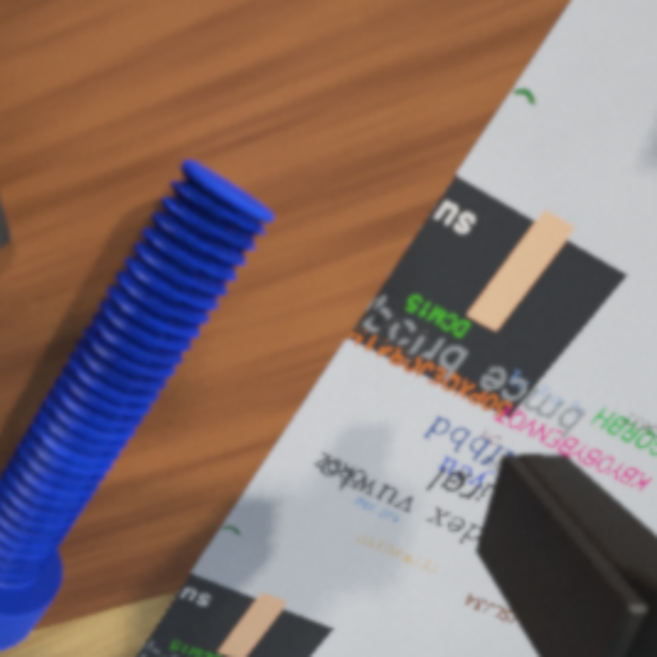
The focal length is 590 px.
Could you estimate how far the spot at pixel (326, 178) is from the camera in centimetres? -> roughly 12.5 centimetres
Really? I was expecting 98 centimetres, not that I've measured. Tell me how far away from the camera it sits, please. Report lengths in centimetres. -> roughly 12.5 centimetres
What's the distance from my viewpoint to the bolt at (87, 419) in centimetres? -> roughly 10.5 centimetres
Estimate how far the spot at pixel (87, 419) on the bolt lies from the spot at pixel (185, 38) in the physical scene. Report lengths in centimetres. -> roughly 7.4 centimetres
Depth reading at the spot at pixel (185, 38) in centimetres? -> roughly 10.9 centimetres
